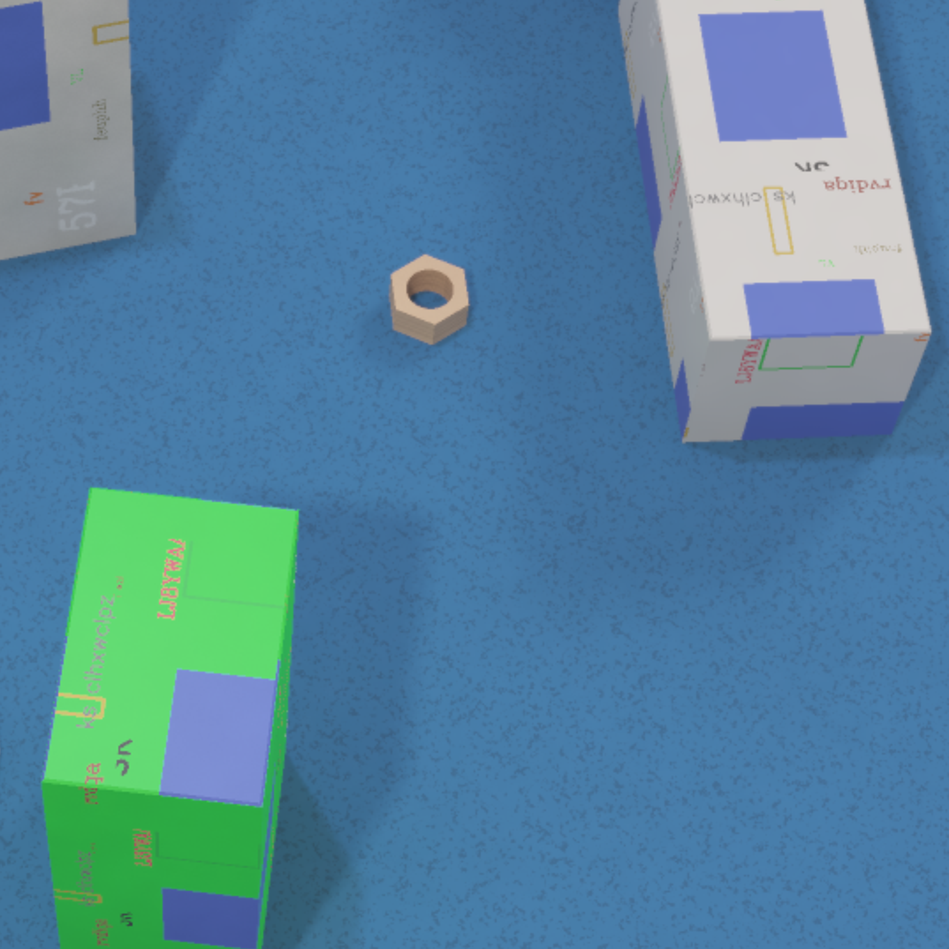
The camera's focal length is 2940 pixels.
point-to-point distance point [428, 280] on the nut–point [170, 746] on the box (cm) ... 30.7
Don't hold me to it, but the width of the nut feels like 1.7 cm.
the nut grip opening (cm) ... 2.6
